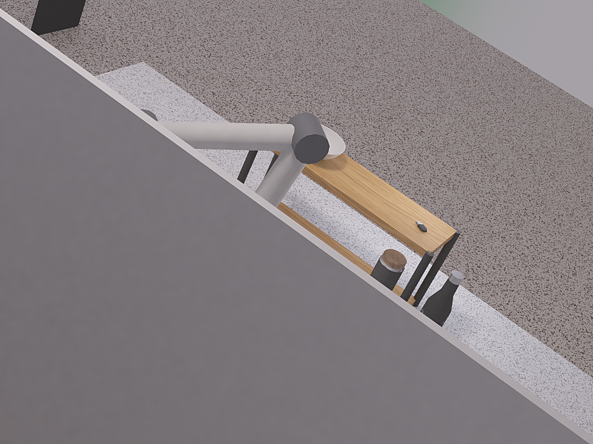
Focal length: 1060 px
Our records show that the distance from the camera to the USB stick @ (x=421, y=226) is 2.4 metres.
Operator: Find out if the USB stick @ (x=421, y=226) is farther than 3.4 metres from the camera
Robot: No.
